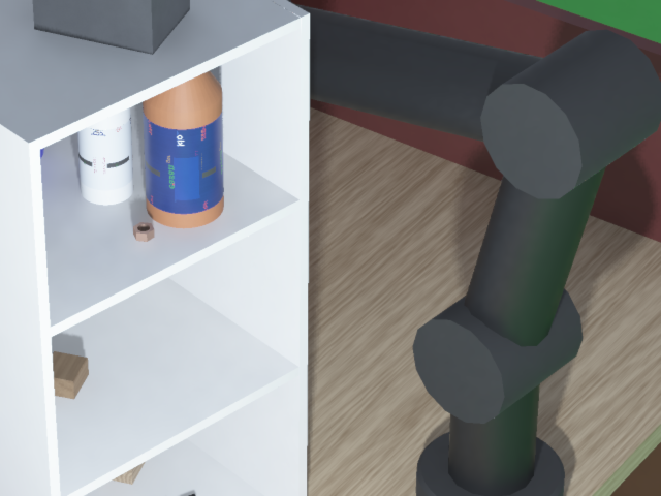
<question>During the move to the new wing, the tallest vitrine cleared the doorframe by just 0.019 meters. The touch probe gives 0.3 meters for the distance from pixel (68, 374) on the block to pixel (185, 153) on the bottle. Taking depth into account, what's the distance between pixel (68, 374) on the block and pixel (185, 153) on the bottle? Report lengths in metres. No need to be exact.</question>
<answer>0.3 meters</answer>
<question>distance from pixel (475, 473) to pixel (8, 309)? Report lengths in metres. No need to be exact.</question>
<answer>0.6 meters</answer>
